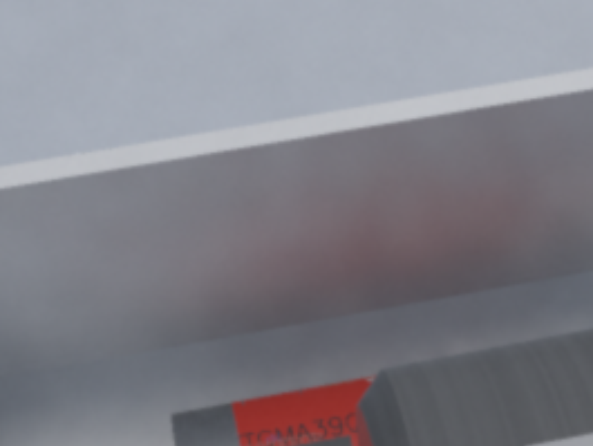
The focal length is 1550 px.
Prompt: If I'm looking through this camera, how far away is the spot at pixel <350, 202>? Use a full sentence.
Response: The camera sees the spot at pixel <350, 202> at a depth of 0.358 m.

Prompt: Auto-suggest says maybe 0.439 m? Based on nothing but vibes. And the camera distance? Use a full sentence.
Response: The spot at pixel <350, 202> has a depth from the camera of 0.358 m.

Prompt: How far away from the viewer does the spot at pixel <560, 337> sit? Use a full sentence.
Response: The spot at pixel <560, 337> has a depth from the camera of 0.298 m.

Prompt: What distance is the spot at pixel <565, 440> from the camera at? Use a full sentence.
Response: The z-distance from the camera to the spot at pixel <565, 440> is 0.27 m.

